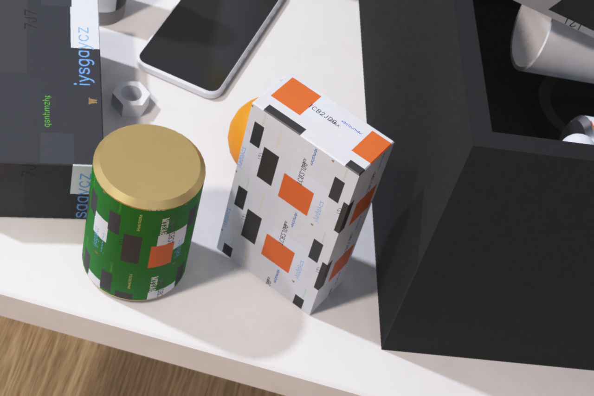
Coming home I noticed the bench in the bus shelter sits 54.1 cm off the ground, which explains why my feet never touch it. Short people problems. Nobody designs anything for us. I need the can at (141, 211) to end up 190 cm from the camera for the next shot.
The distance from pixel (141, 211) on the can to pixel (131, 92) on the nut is 22.2 cm.
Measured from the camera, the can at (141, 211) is 82.4 cm away.
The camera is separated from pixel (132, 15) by 108.7 cm.
